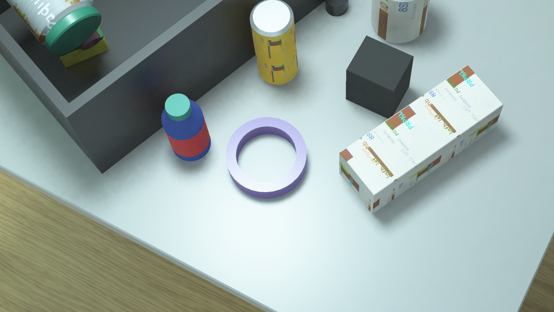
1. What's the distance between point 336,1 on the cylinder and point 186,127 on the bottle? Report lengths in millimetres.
287 mm
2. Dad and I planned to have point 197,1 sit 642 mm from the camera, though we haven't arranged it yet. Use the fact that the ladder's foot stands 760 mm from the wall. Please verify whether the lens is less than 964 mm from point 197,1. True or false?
false
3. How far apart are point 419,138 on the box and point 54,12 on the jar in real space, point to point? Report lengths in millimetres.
459 mm
